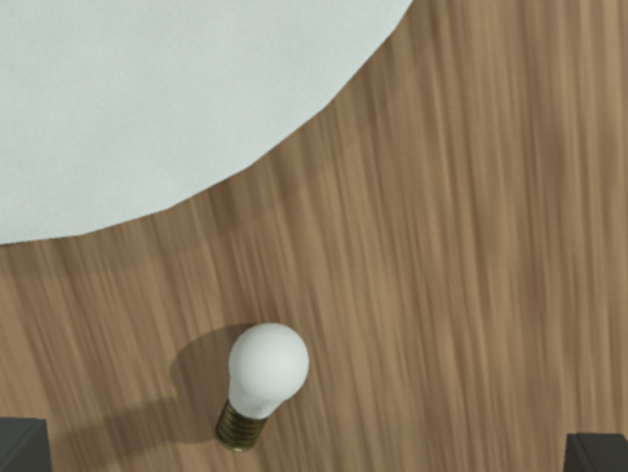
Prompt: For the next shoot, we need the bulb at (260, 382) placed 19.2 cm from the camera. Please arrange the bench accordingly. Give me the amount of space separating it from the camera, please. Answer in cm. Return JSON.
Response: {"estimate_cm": 15.6}

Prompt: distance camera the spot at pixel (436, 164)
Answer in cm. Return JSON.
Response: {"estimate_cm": 15.2}

